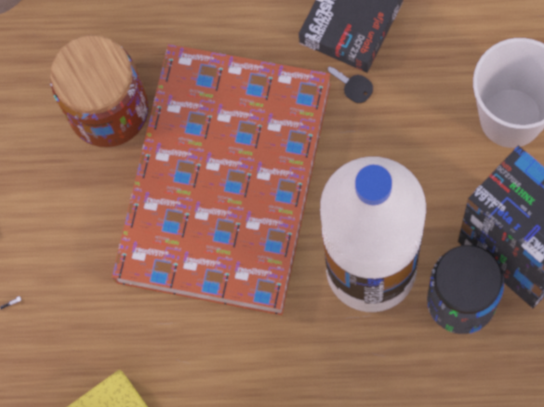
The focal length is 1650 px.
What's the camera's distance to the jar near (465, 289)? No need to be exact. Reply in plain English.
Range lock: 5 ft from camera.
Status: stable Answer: The distance between the lens and the jar near (465, 289) is 5 ft.
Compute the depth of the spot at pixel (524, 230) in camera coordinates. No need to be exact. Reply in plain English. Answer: The distance between the lens and the spot at pixel (524, 230) is 5 ft.
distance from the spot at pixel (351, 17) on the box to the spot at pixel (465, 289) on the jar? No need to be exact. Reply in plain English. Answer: The segment joining the spot at pixel (351, 17) on the box and the spot at pixel (465, 289) on the jar has a length of 1 ft.
